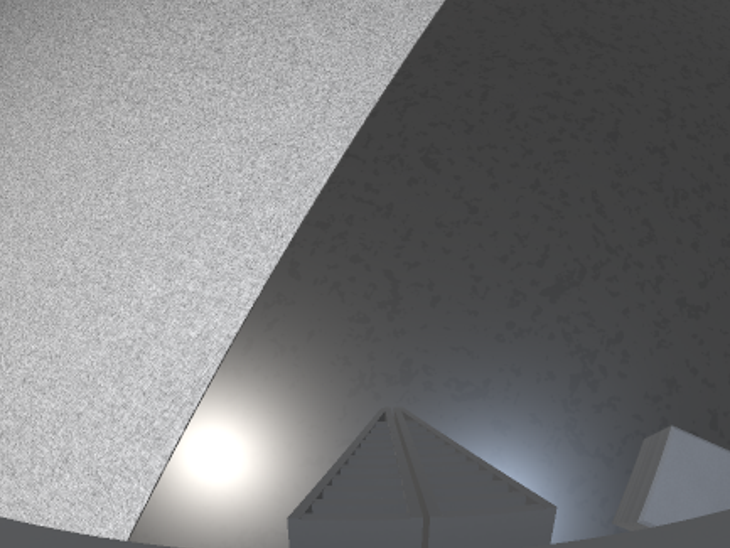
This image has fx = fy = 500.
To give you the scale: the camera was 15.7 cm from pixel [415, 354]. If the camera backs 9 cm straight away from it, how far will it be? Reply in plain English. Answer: Going by the figure you gave, it's 24.7 cm.
